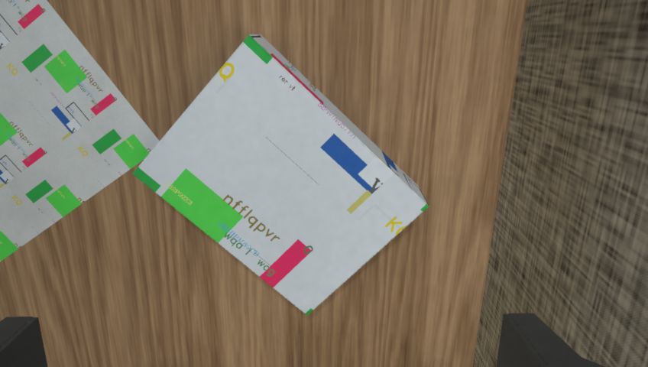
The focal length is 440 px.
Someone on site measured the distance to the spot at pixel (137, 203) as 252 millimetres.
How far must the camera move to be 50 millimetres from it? It works out to 202 millimetres.
